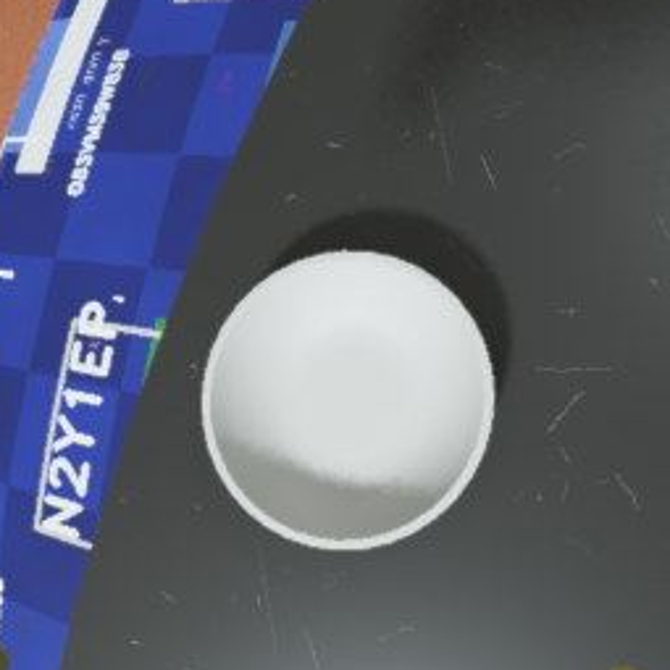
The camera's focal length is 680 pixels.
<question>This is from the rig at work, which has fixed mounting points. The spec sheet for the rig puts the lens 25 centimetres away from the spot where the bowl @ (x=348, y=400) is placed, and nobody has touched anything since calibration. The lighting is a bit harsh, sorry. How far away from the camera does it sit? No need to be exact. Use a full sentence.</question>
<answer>Measured from the camera, the bowl @ (x=348, y=400) is 25 centimetres away.</answer>
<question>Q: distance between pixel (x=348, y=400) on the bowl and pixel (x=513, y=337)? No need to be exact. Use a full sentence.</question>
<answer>From pixel (x=348, y=400) on the bowl to pixel (x=513, y=337) it is 7 centimetres.</answer>
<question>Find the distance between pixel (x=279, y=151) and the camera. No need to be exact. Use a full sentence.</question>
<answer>Seen from the camera, pixel (x=279, y=151) lies at a depth of 28 centimetres.</answer>
